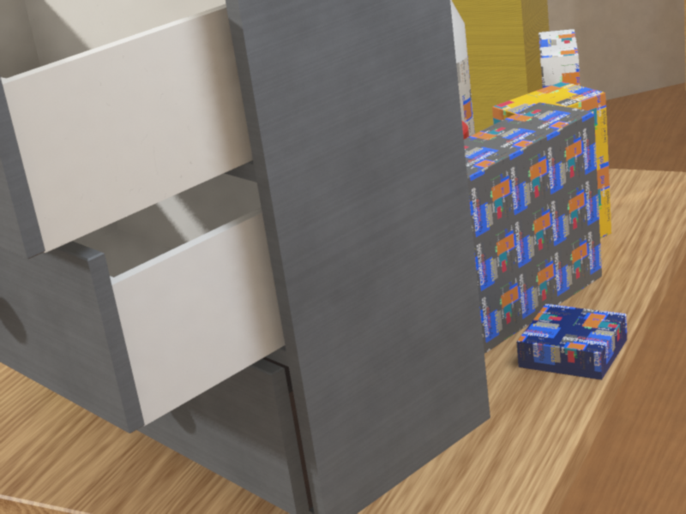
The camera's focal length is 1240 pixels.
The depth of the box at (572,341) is 42 inches.
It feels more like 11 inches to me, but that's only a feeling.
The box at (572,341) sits 42 inches from the camera.
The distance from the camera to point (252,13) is 30 inches.
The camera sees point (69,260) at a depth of 29 inches.
